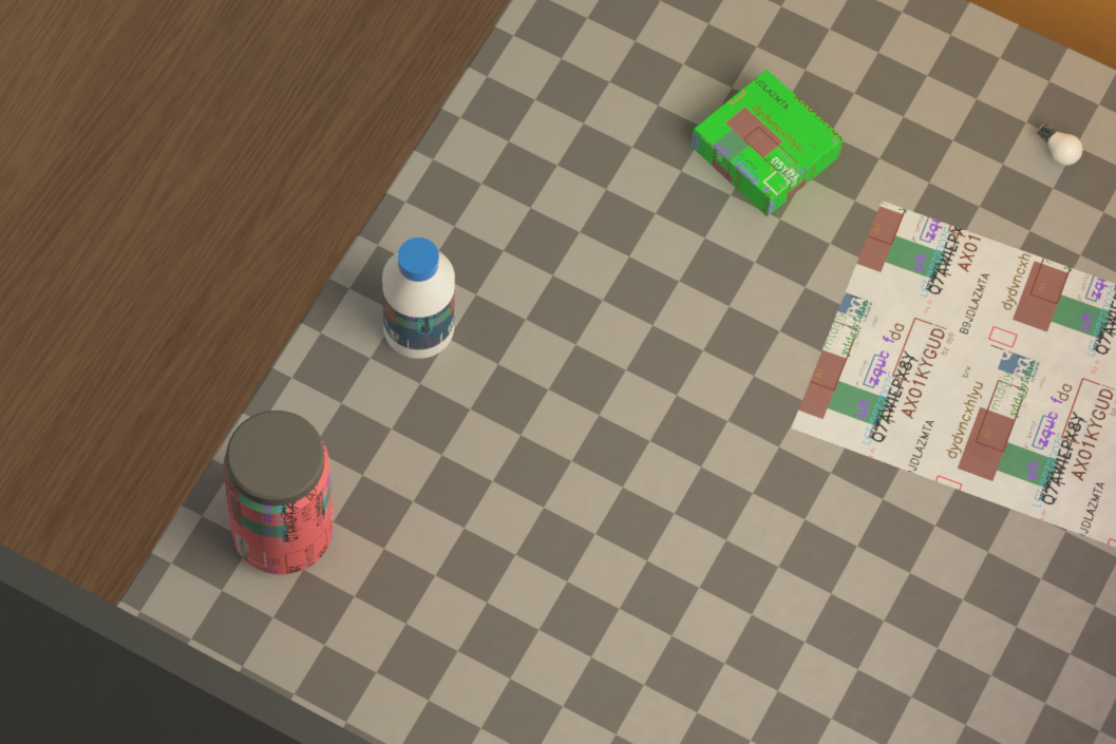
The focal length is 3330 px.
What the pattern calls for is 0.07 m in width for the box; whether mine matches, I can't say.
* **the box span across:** 0.09 m
